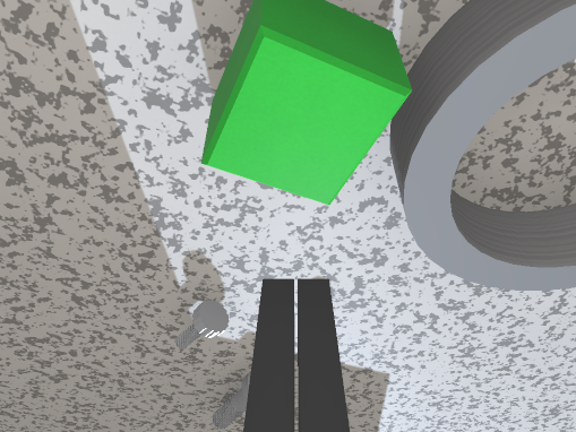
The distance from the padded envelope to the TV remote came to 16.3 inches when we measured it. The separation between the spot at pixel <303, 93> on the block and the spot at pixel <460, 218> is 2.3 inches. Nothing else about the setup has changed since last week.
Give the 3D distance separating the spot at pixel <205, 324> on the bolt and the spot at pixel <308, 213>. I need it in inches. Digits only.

2

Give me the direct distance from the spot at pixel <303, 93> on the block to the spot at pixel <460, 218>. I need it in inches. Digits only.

2.3

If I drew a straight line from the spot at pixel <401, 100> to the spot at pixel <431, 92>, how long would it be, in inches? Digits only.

0.5

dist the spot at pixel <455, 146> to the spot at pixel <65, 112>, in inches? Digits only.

3.3

